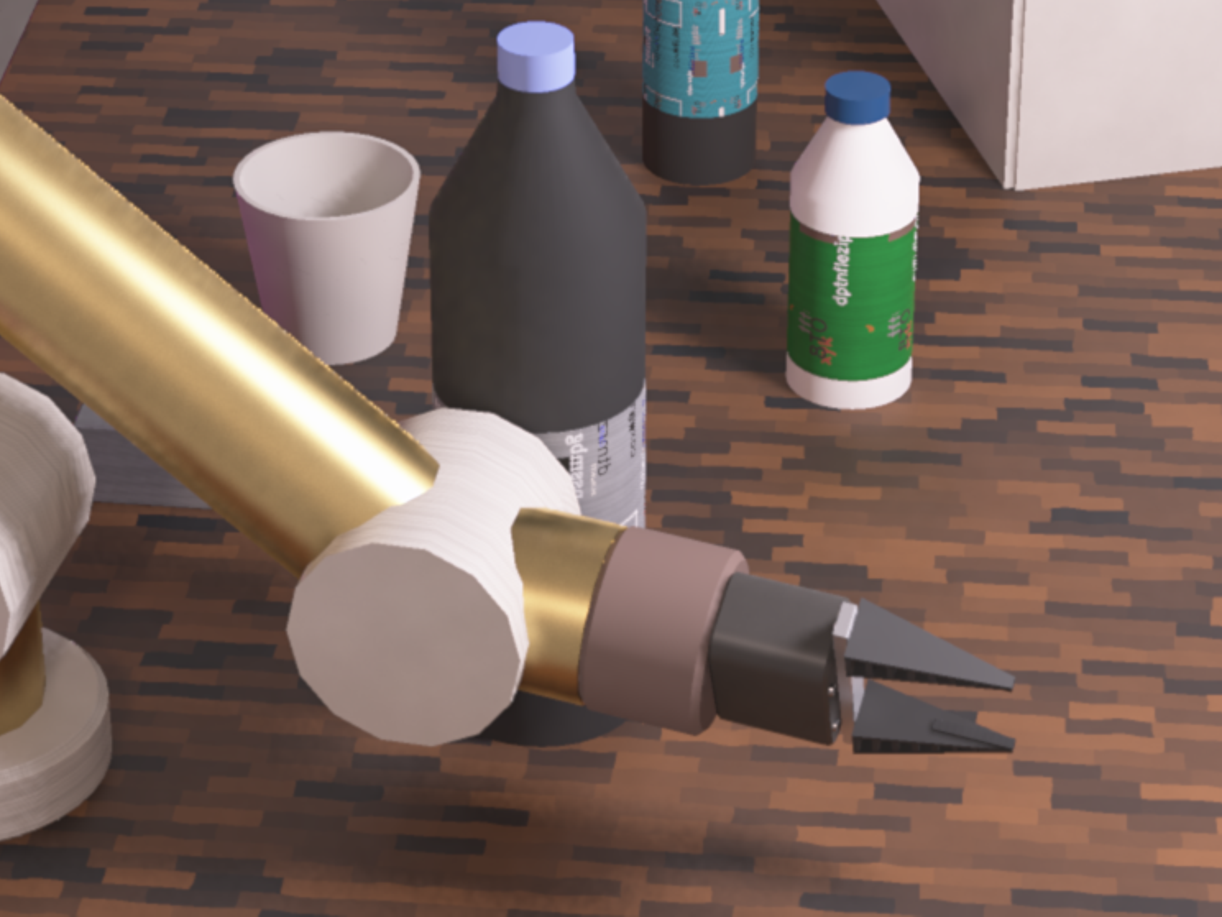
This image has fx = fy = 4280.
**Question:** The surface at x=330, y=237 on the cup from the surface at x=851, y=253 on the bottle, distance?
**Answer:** 25cm

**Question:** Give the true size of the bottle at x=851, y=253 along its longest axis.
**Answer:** 16cm

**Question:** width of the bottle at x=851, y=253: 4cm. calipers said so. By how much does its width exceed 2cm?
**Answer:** 2cm

